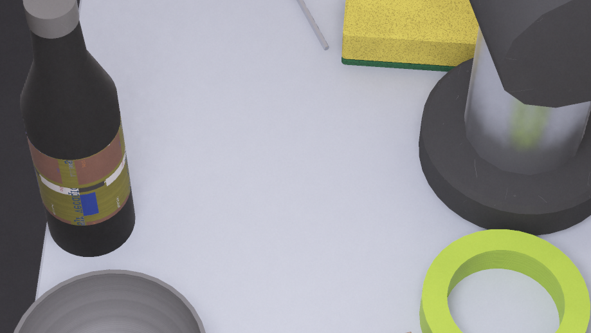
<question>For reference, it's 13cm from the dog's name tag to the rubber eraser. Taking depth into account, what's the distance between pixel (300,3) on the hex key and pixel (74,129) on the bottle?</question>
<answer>29.4cm.</answer>
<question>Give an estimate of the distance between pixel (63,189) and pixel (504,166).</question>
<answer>29.5cm.</answer>
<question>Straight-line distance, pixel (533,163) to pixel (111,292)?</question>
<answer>29.2cm.</answer>
